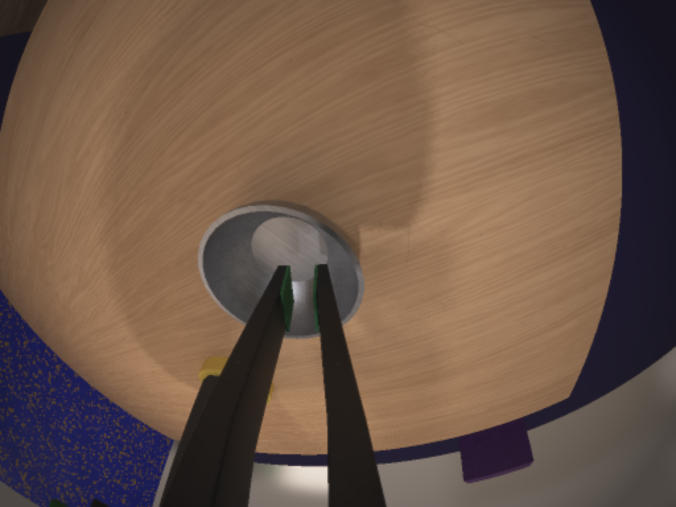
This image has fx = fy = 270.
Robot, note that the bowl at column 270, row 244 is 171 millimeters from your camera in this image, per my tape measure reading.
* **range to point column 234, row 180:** 151 millimeters.
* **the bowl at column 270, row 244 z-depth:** 171 millimeters.
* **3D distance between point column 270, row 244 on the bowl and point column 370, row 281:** 72 millimeters.
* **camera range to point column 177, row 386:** 346 millimeters.
